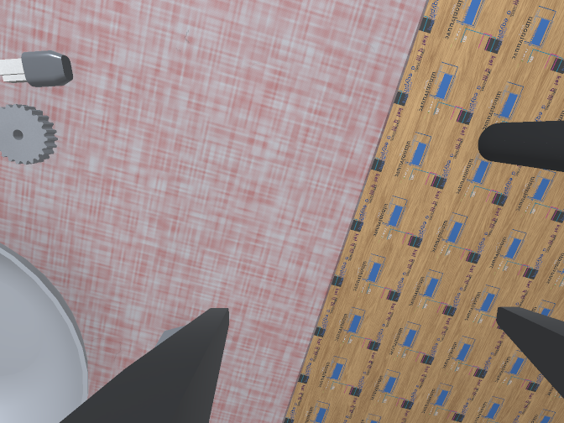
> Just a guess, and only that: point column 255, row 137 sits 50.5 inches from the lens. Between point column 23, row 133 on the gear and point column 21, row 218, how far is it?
2.3 inches
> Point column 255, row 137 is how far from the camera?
8.1 inches
